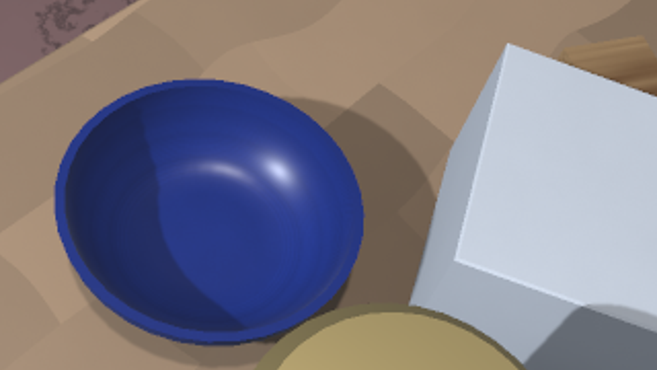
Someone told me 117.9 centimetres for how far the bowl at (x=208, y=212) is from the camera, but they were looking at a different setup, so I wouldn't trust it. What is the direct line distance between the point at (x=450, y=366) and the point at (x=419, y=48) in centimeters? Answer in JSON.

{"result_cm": 23.1}

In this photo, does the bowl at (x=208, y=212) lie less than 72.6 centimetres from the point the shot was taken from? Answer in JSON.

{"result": true}

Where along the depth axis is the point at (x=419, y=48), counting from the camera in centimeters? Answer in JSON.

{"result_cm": 39.6}

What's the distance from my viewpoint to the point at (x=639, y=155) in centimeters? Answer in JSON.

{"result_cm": 30.4}

